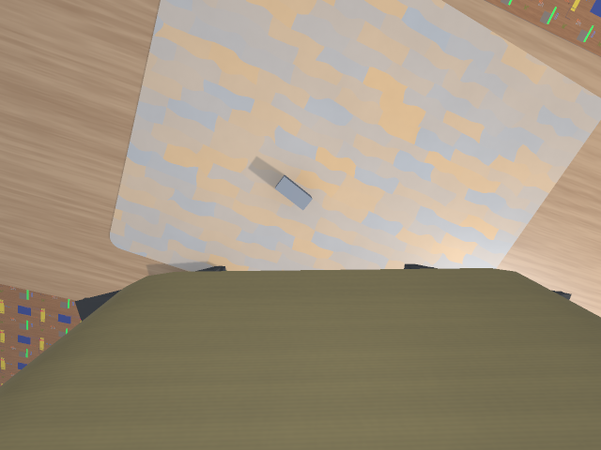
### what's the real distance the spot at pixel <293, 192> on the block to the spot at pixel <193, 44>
about 197 millimeters

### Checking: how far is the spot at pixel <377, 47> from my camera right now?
about 272 millimeters

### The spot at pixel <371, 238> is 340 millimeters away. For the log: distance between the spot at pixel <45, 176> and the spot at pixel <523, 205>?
about 641 millimeters

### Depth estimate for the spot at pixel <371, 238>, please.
340 millimeters

